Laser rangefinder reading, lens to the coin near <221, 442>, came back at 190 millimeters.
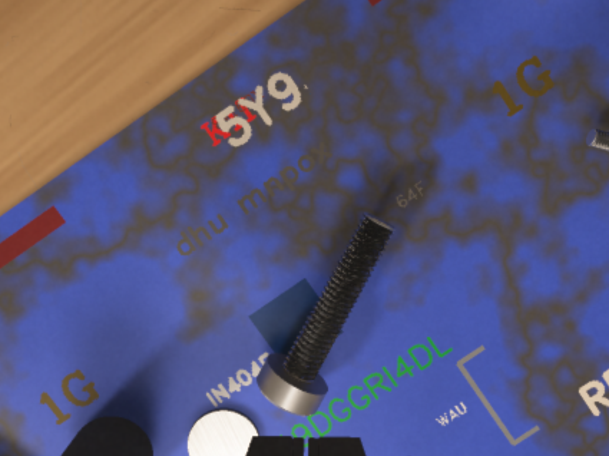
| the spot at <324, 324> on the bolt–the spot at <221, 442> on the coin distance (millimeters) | 57 |
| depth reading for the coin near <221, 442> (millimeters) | 190 |
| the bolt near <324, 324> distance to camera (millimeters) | 169 |
